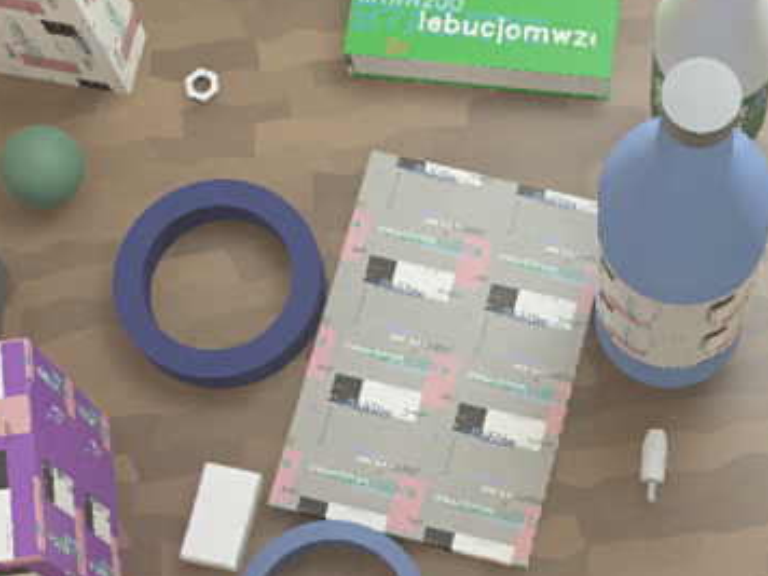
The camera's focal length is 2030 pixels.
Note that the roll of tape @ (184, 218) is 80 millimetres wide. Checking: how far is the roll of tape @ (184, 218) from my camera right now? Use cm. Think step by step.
Real size ≈ 8.0 cm (as stated)
Edge pixels: (126, 331), (313, 237)
Size in pixels = √((313 − 126)² + (331 − 237)²) = 209 px
Distance = focal length × real size ÷ size in pixels = 2030 × 8.0 ÷ 209 = 77.7 cm
